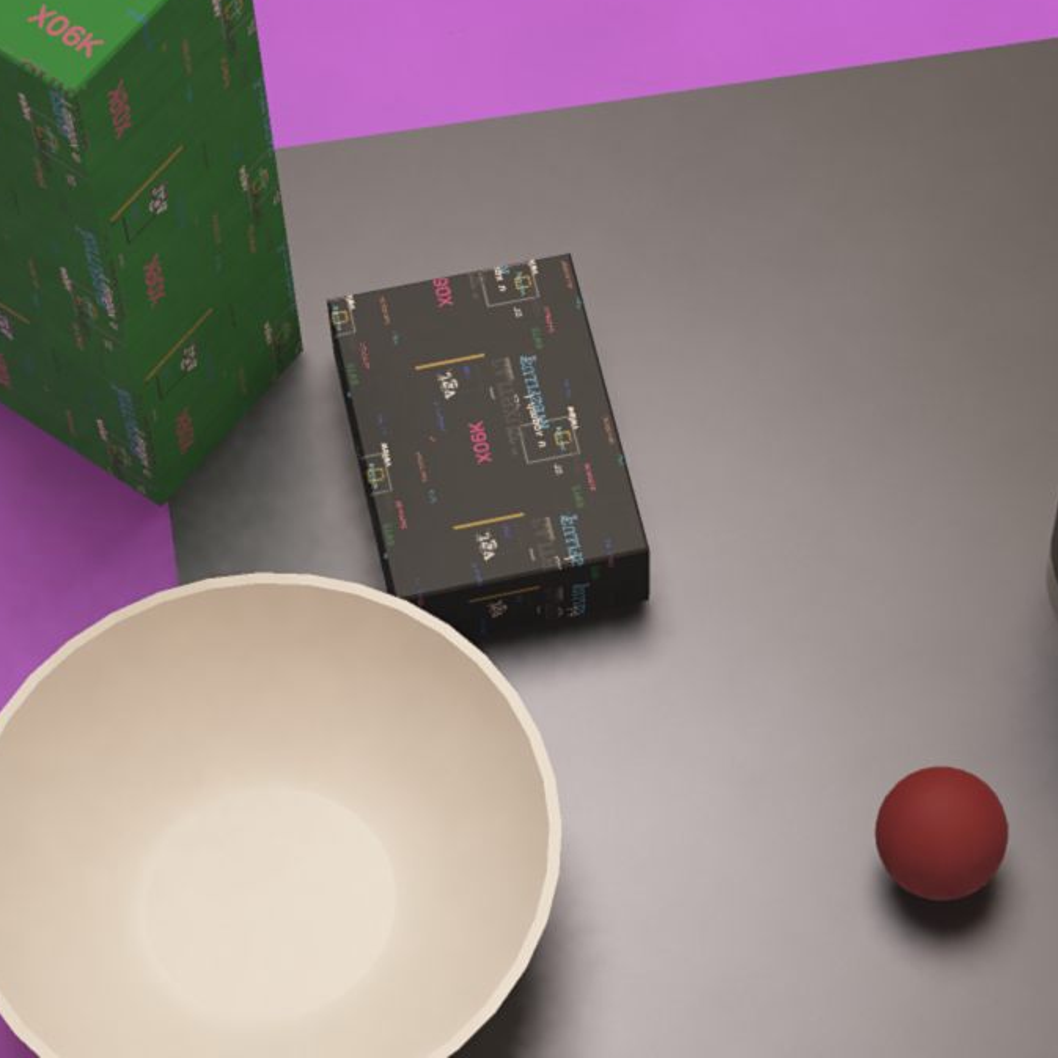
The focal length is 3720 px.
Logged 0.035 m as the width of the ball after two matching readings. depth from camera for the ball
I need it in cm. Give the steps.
Actual size ≈ 3.5 cm (from the question)
Endpoints: (876, 833), (1006, 833)
Size in pixels = 1006 - 876 = 130 px
Distance from the camera = focal length × actual size / size in pixels = 3720 × 3.5 / 130 = 100.2 cm
